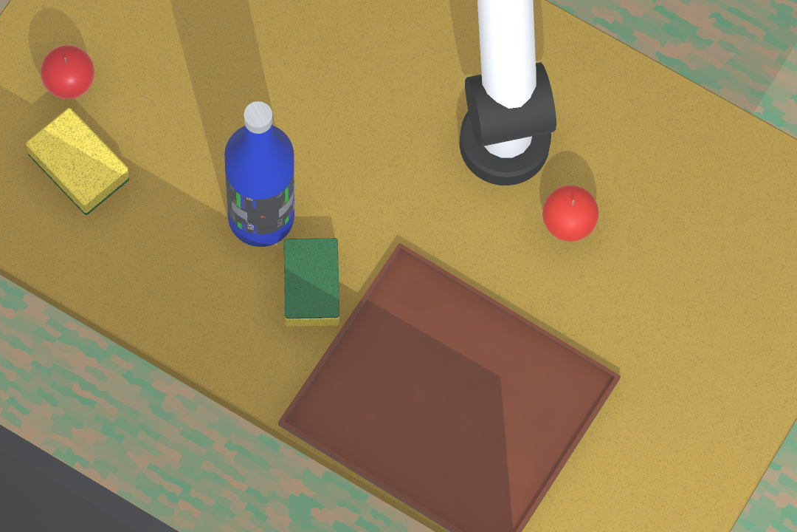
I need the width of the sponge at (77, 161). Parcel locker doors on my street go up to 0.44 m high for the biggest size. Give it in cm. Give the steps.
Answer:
Depth ~ 383.8 cm
Endpoints: (54, 183), (100, 139)
Apparent size = sqrt((100 - 54)**2 + (183 - 139)**2) = 64 px
Focal length ~ 3370 px
Actual size = depth * apparent size / focal length = 383.8 * 64 / 3370 = 7.3 cm
